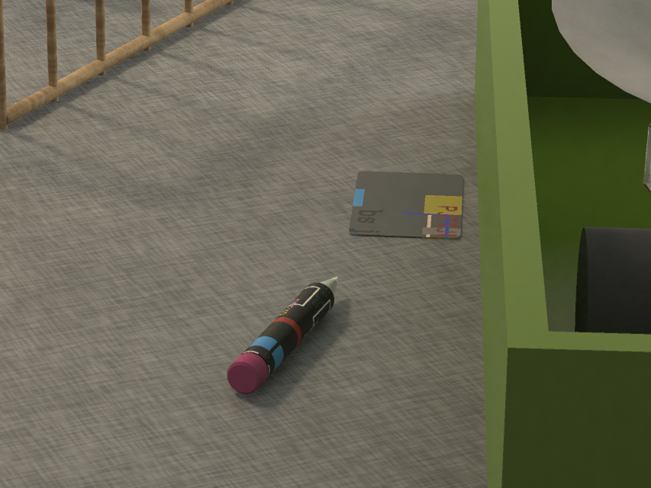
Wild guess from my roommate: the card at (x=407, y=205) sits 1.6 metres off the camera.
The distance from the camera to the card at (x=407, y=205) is 1.229 metres.
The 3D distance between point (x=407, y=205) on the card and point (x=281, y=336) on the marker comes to 0.194 metres.
